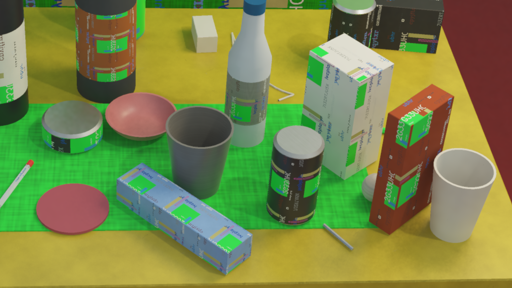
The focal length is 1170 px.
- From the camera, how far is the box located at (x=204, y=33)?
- 1.83 m
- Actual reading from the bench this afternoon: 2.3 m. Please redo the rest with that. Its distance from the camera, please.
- 2.3 m
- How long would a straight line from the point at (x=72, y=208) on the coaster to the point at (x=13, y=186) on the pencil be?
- 0.11 m
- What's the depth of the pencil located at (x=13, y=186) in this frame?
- 1.95 m
